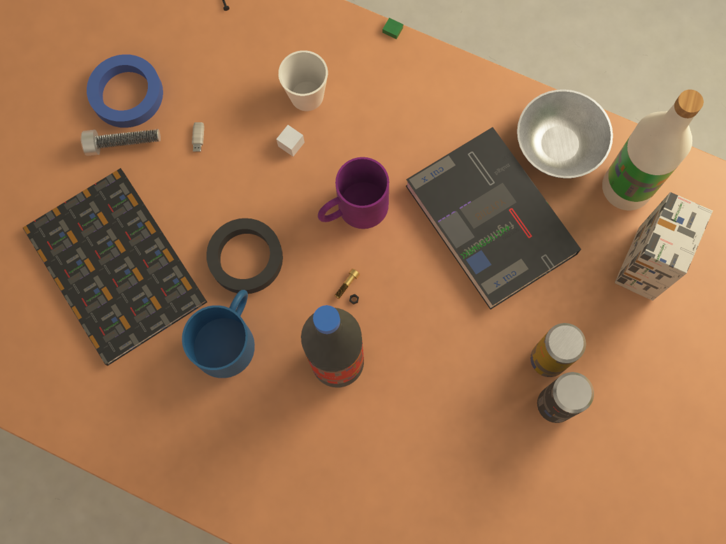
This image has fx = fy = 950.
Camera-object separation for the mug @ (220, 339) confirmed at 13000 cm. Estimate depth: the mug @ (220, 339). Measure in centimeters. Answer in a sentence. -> 13000 cm can't be right. It looks like about 137.3 cm.
